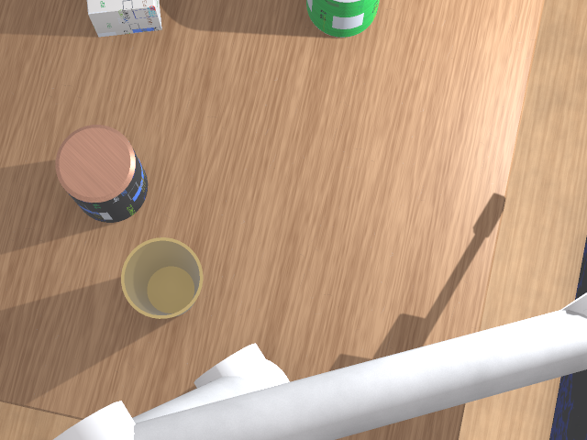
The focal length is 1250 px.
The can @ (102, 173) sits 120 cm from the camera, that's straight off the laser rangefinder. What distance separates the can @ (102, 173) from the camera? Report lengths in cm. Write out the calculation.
Depth = 120.0 cm, as given
No estimate is needed, so the answer is 120.0 cm.
